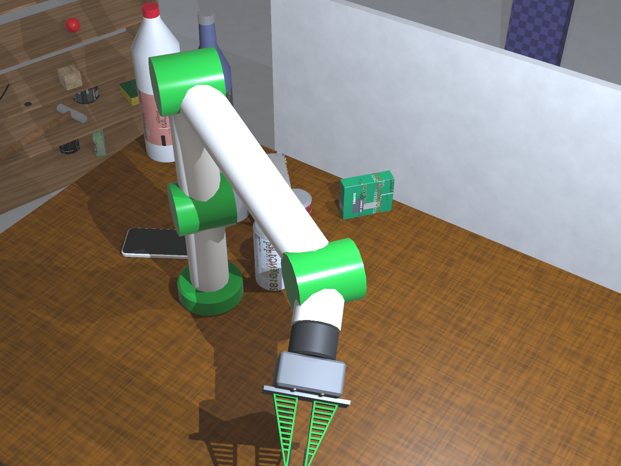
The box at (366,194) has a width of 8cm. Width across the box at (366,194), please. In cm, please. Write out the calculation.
Actual size = 8.0 cm (given)
No estimate is needed, so the answer is 8.0 cm.
